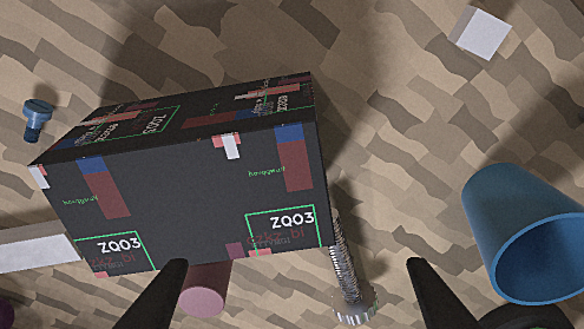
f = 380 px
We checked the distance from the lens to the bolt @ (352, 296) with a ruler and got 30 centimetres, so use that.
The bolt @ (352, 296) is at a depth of 30 centimetres.
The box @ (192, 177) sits 19 centimetres from the camera.
